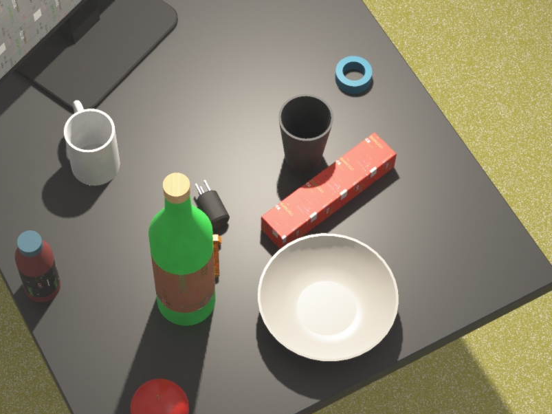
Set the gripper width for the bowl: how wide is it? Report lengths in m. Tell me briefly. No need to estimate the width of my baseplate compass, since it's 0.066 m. For the bowl, the width is 0.18 m.
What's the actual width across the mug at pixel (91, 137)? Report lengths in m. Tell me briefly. The width across the mug at pixel (91, 137) works out to 0.06 m.
